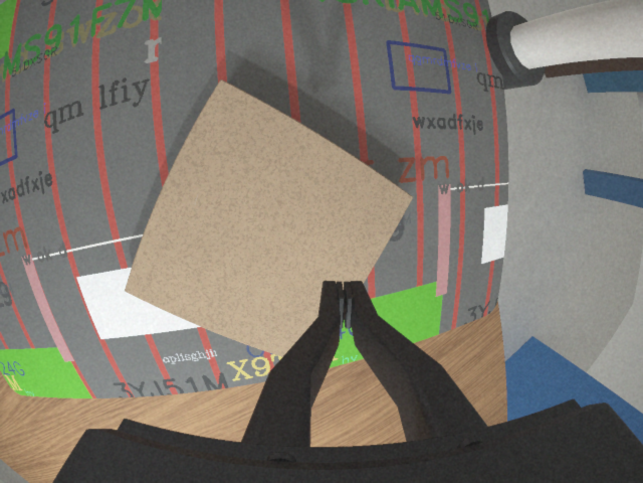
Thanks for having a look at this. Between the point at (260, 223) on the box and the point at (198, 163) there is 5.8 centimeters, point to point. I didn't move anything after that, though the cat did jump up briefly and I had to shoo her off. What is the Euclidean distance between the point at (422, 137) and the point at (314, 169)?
11.2 centimeters
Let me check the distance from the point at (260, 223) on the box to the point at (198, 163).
5.8 centimeters
